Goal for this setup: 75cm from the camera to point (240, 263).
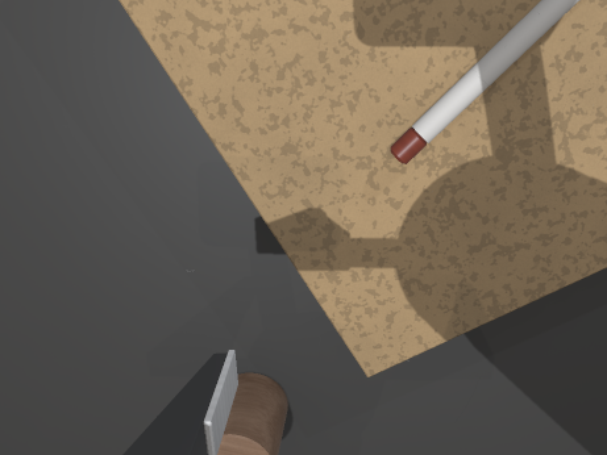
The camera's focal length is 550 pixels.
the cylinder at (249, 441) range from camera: 22.3cm
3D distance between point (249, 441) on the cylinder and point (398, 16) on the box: 17.2cm
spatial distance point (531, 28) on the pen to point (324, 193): 9cm
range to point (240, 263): 24.4cm
